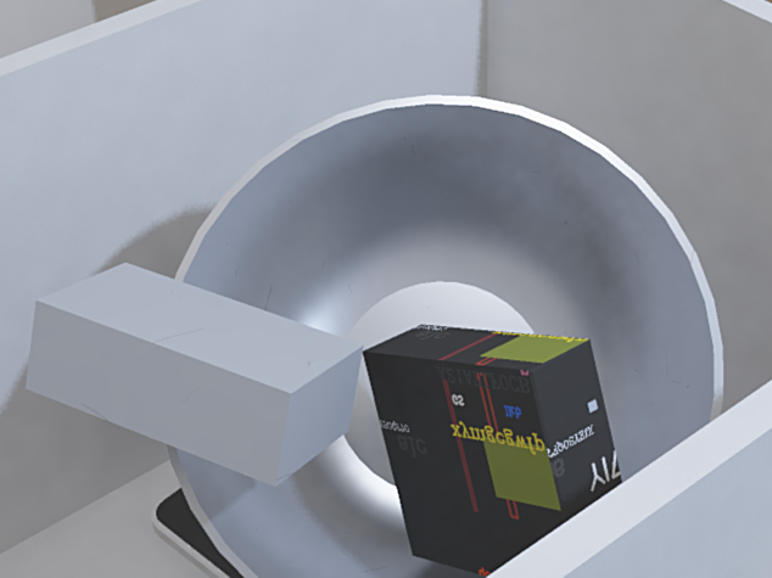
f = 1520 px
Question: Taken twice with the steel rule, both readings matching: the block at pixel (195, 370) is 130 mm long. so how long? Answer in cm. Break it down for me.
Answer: True size ≈ 13.0 cm (from the question)
No estimate is needed, so the answer is 13.0 cm.
